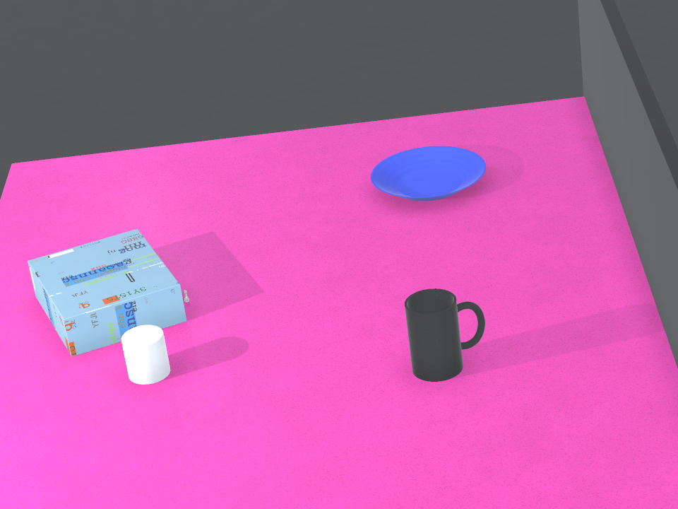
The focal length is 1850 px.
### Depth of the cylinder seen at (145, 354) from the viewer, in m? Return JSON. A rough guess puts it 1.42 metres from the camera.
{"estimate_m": 2.48}

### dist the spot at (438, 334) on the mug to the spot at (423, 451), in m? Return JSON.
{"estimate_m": 0.18}

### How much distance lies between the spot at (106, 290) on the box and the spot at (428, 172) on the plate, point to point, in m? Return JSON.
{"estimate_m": 0.61}

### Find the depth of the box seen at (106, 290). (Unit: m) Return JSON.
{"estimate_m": 2.62}

